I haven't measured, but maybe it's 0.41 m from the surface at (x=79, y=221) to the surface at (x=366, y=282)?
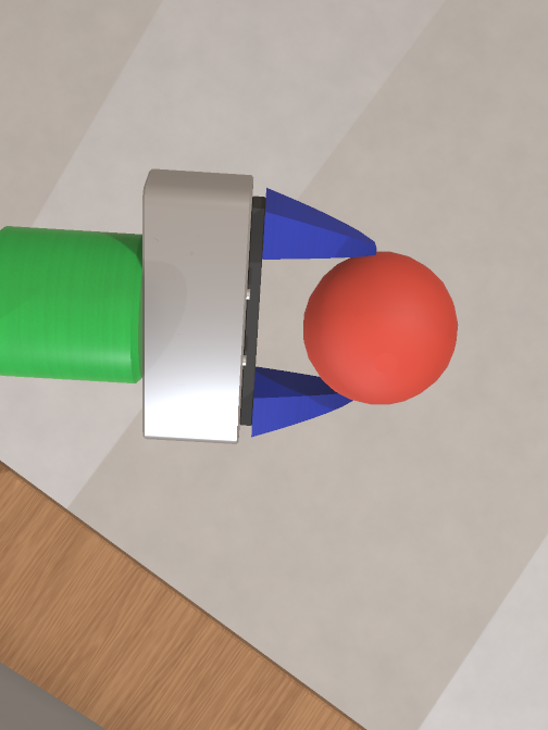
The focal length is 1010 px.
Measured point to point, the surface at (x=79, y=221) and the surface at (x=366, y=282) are 1.21 m apart.
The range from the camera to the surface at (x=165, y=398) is 0.47 m.
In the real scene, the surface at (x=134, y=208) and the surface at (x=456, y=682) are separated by 0.87 m, point to point.
